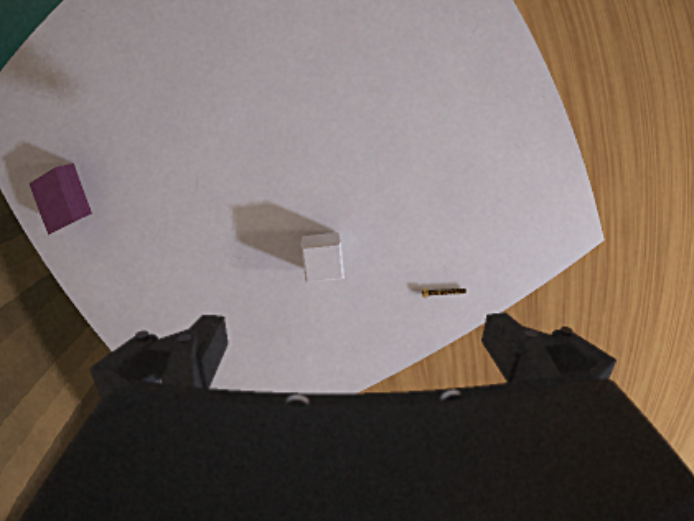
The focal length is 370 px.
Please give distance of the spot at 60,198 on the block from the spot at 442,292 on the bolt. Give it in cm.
Going straight from the spot at 60,198 on the block to the spot at 442,292 on the bolt covers 25.7 centimeters.
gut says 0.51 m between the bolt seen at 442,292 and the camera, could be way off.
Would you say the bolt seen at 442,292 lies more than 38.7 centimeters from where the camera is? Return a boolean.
false
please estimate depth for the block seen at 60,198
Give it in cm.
Measured from the camera, the block seen at 60,198 is 17.8 centimeters away.
